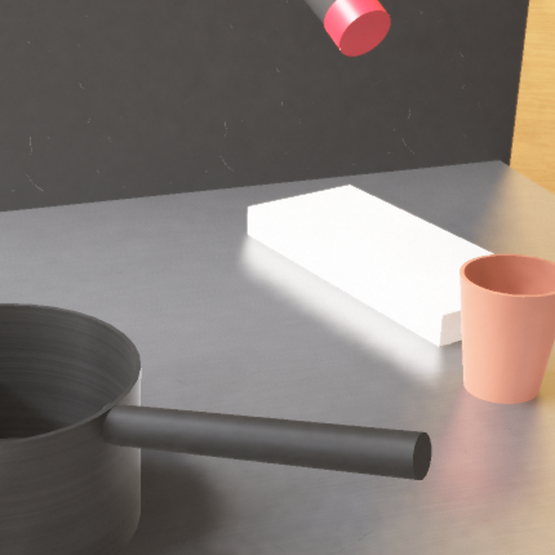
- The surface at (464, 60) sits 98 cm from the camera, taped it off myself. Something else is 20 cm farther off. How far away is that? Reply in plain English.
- That would be 118 cm.
